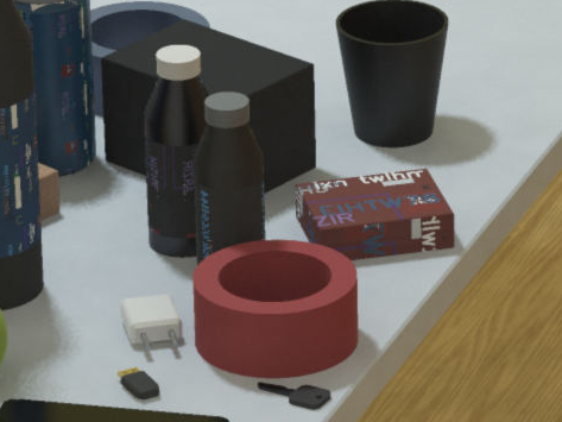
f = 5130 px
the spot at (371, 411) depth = 4.84 m
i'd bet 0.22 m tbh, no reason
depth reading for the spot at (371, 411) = 4.84 m
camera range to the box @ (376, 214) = 3.54 m
